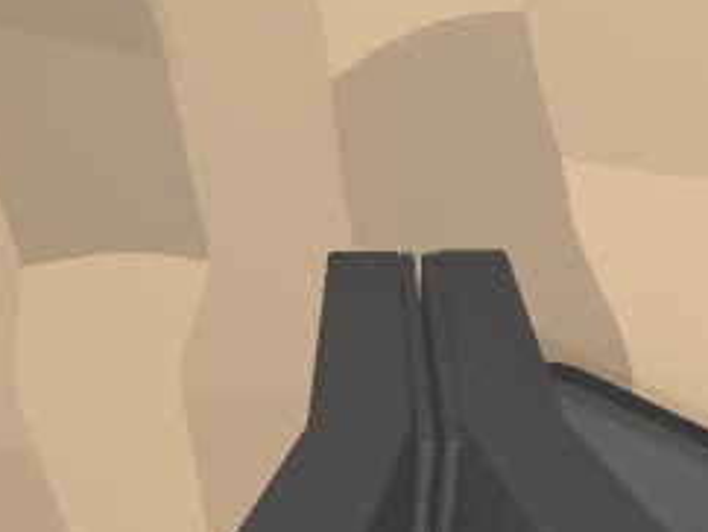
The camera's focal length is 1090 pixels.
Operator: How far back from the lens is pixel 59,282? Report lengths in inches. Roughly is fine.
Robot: 7in
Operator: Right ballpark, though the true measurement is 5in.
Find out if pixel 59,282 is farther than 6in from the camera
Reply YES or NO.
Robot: NO
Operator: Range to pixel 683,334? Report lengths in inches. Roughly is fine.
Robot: 5in
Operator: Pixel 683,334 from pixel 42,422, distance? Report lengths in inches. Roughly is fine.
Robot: 3in
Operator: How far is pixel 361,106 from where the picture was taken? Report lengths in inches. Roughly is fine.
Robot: 4in
